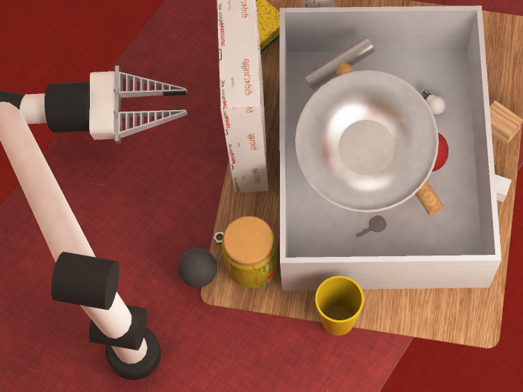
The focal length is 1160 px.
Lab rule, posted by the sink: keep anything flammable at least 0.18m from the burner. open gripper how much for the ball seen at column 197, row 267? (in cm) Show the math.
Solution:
Depth: about 164.8 cm
Endpoints: (177, 267), (216, 267)
Size in pixels = 216 - 177 = 39 px
Real size = depth * size in pixels / focal length = 164.8 * 39 / 1160 = 5.5 cm
